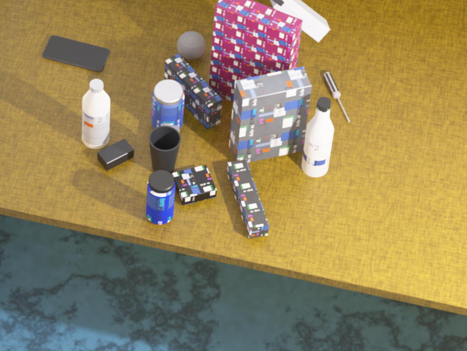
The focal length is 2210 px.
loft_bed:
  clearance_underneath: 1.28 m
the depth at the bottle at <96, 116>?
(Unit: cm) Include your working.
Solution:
Real span ≈ 6.1 cm
Edge pixels: (82, 113), (109, 114)
Span in pixels = √((109 - 82)² + (114 - 113)²) = 27 px
Distance from the camera = focal length × real span / span in pixels = 2210 × 6.1 / 27 = 499.3 cm
